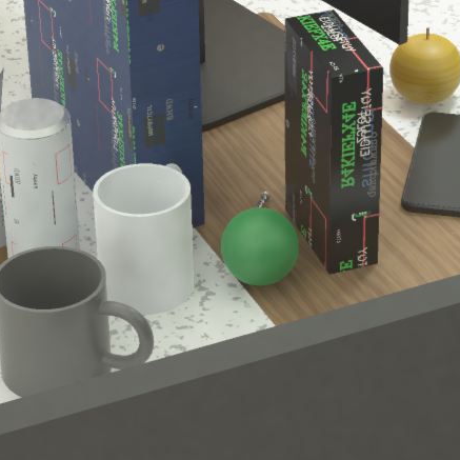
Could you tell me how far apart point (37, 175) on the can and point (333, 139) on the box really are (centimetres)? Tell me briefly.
Looks like 21 cm.
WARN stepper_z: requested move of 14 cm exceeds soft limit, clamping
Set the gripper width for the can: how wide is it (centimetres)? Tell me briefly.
Probably around 5 cm.
